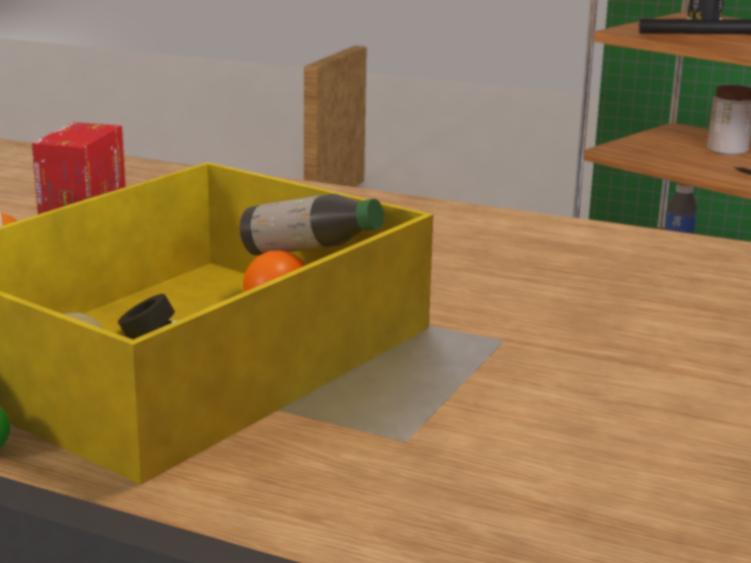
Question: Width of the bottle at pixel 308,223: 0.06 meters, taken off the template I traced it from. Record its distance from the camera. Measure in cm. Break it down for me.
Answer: Actual size ≈ 6.0 cm (as stated)
Endpoints: (308, 197), (315, 248)
Size in pixels = sqrt((315 - 308)^2 + (248 - 197)^2) = 51 px
Focal length ≈ 1260 px
Distance = focal length * actual size / size in pixels = 1260 * 6.0 / 51 = 148.2 cm
